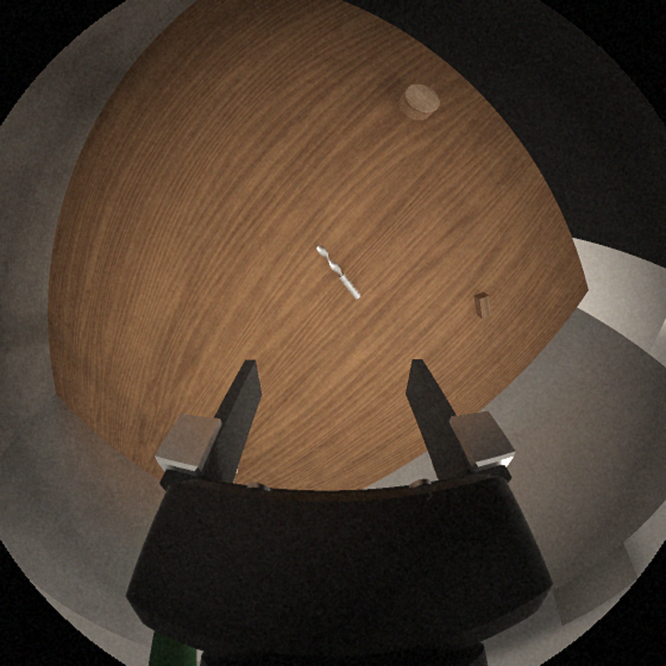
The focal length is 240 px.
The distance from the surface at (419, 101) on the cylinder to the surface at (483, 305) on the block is 28.5cm.
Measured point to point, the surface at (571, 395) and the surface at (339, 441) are 51.4cm apart.
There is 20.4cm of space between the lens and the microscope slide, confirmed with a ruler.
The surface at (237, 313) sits 32.4cm from the camera.
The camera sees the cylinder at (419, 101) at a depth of 17.7cm.
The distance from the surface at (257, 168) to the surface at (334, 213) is 11.4cm.
